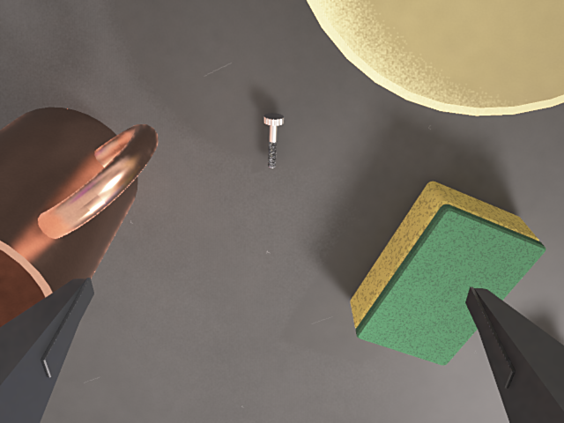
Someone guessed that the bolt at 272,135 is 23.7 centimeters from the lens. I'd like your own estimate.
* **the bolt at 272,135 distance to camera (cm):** 22.4
